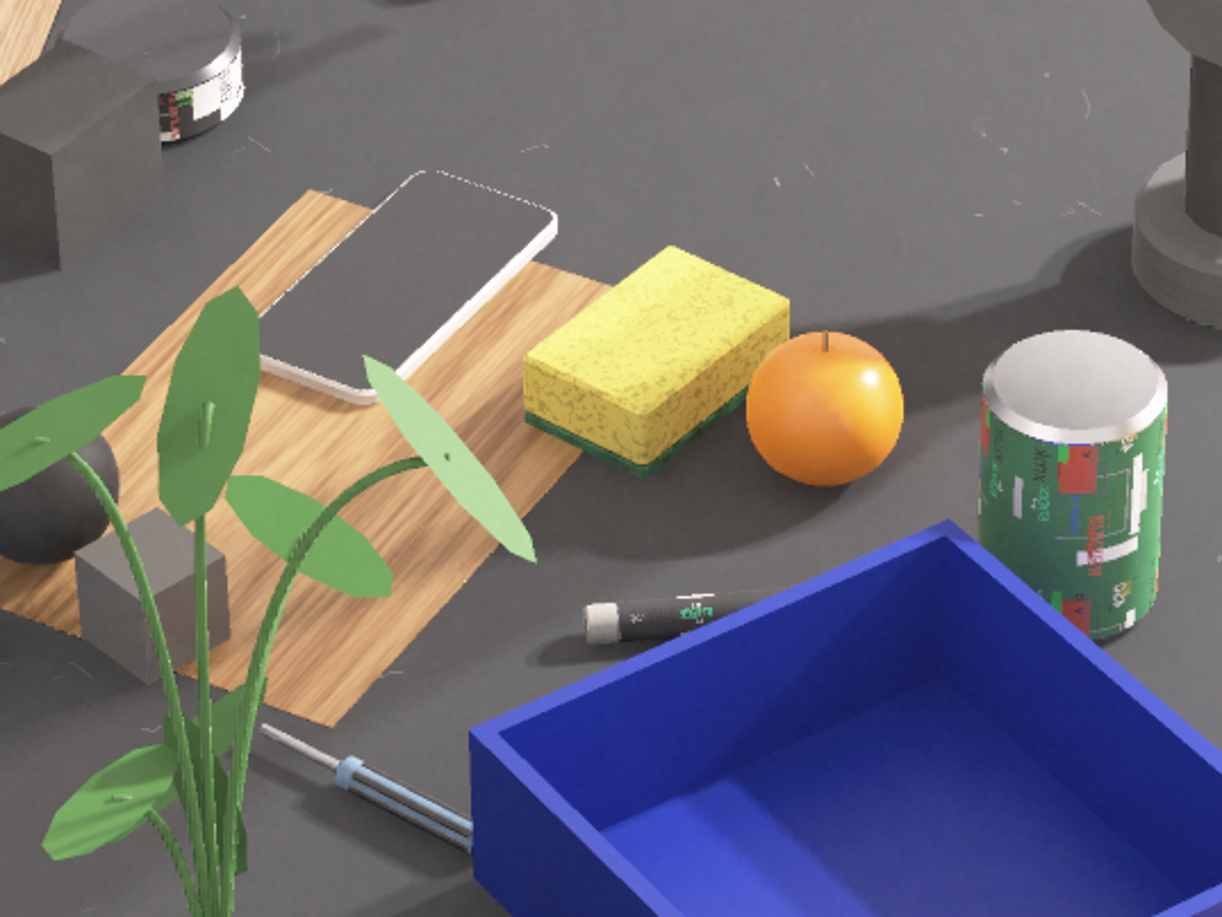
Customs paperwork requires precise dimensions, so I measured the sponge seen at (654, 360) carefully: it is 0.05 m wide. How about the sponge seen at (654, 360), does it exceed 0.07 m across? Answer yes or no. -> No.
